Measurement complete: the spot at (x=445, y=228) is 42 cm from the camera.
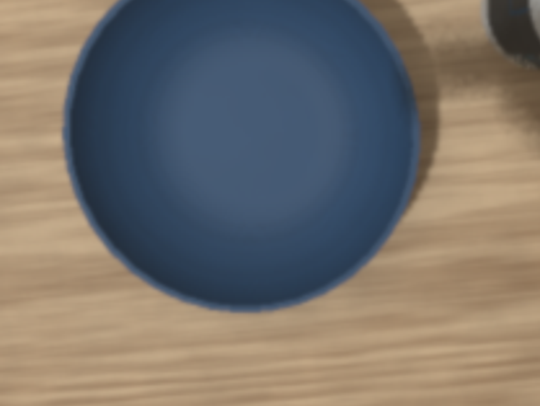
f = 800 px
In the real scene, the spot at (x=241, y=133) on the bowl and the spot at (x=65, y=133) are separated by 8.8 cm, point to point.
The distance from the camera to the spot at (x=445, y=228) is 42 cm.
